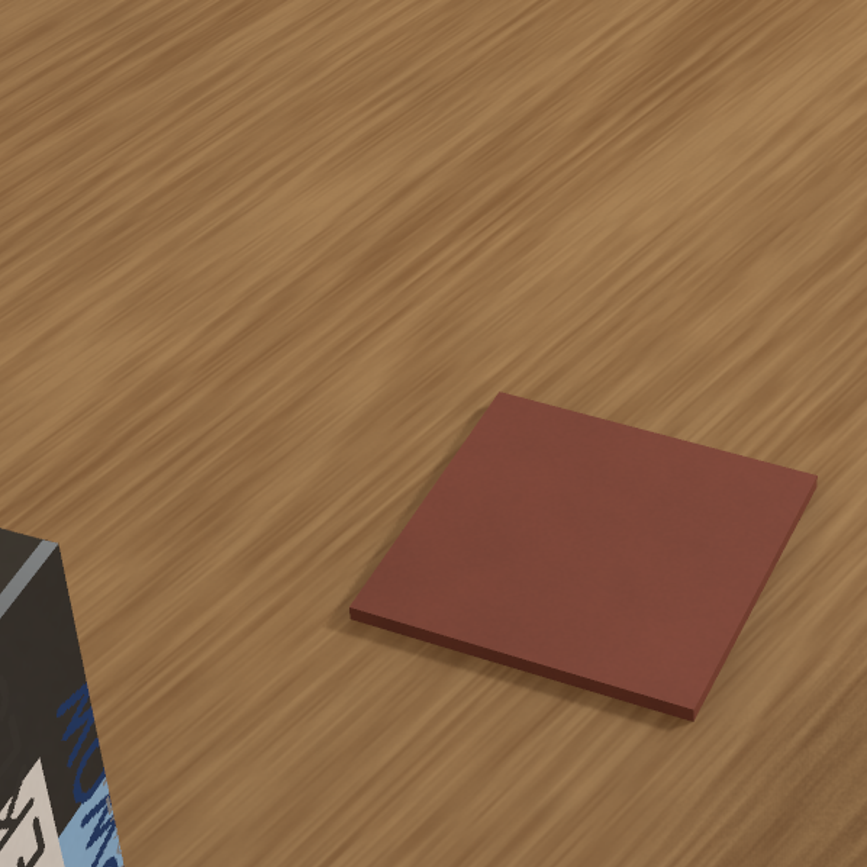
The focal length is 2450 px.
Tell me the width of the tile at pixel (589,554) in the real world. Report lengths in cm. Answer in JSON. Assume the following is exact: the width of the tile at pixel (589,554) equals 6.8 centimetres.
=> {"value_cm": 6.8}
